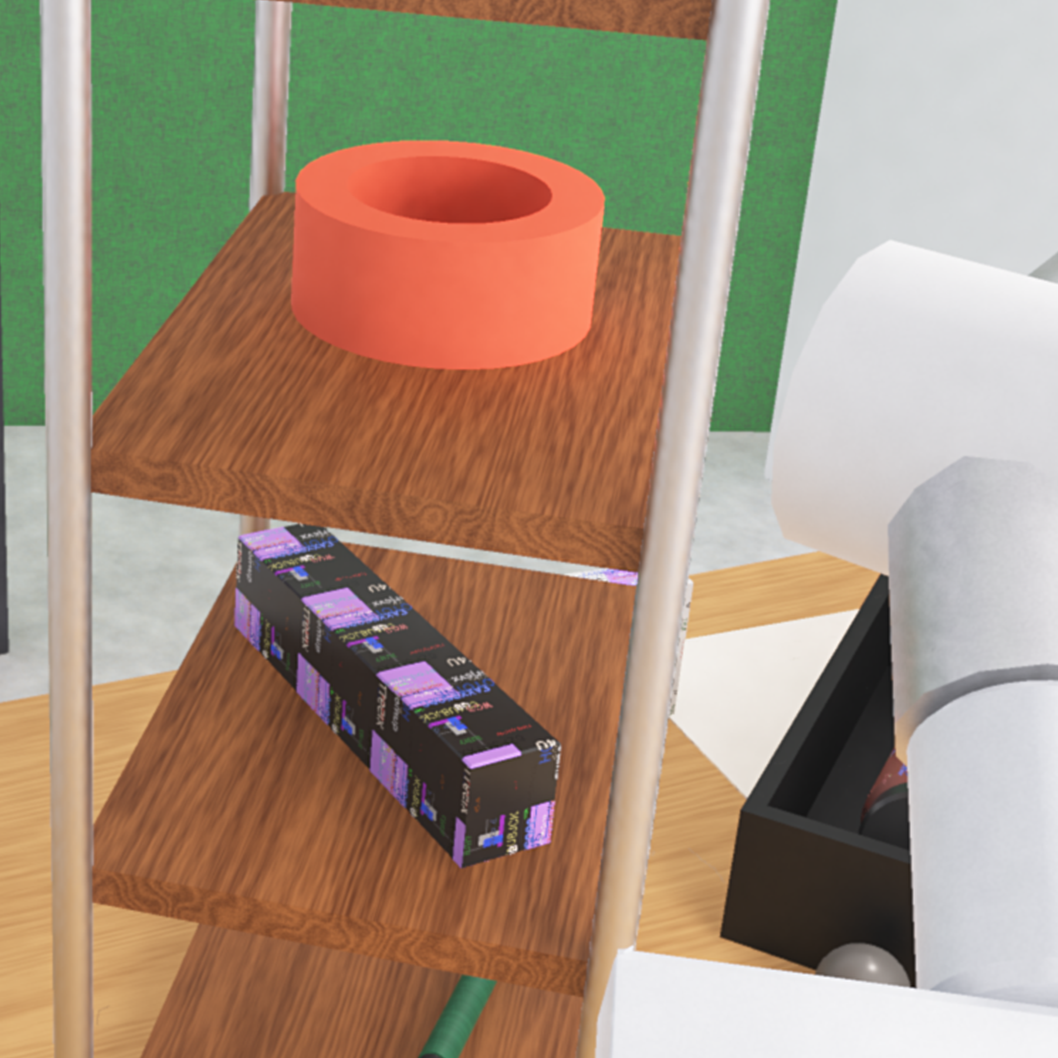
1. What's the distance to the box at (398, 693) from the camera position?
786 mm
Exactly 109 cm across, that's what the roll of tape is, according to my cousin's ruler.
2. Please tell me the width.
I think there's been a mix-up: it looks like 109 mm, not 109 cm.
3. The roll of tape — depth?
735 mm
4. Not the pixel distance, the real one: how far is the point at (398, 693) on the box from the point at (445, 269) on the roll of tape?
163 mm
